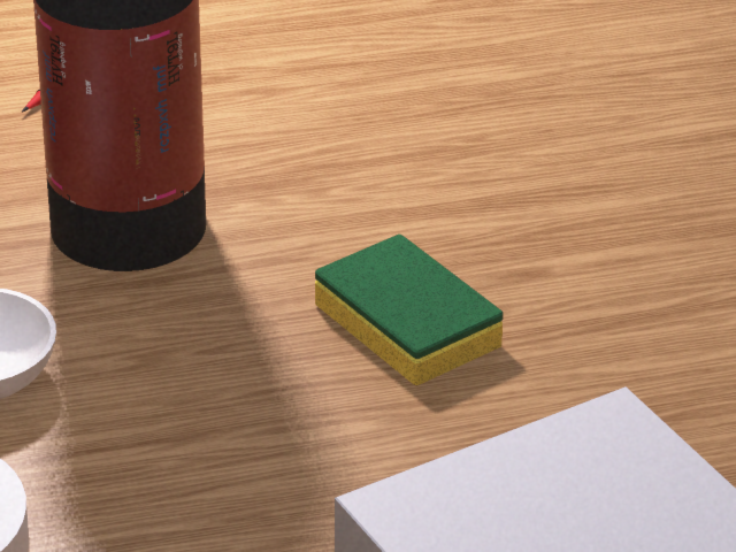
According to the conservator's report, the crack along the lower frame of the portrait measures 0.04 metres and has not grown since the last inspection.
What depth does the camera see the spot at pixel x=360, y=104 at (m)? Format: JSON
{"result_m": 1.7}
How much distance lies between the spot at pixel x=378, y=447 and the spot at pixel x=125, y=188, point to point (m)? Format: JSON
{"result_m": 0.21}
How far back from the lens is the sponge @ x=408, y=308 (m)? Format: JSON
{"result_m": 1.49}
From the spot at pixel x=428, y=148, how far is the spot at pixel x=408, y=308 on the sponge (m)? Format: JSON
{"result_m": 0.19}
